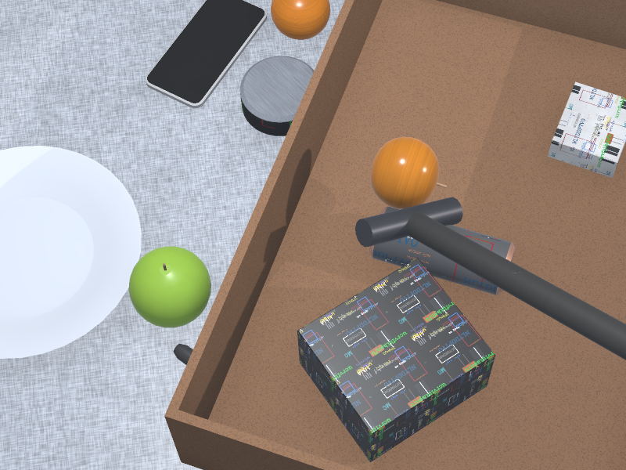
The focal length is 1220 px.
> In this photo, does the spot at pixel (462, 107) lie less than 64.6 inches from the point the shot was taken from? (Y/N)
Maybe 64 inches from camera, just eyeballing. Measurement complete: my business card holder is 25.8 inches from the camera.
Y
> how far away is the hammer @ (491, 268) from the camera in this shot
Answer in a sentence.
I'd estimate 41.8 inches.
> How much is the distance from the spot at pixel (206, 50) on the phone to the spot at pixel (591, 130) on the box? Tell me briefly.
Just about 16.6 inches.
